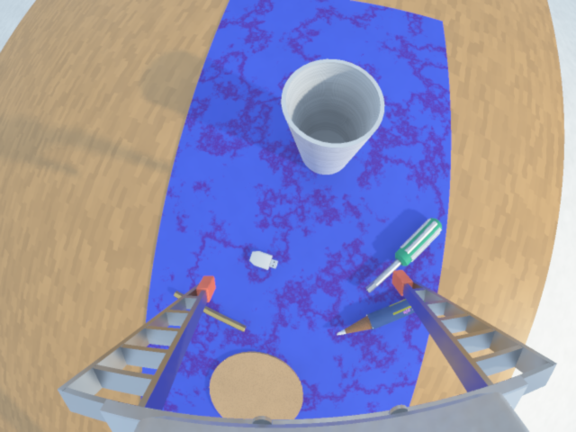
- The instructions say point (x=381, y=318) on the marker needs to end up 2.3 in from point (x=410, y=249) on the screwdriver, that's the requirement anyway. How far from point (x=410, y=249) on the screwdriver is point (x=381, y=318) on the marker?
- approx. 2.8 in
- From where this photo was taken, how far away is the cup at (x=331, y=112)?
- approx. 10.5 in
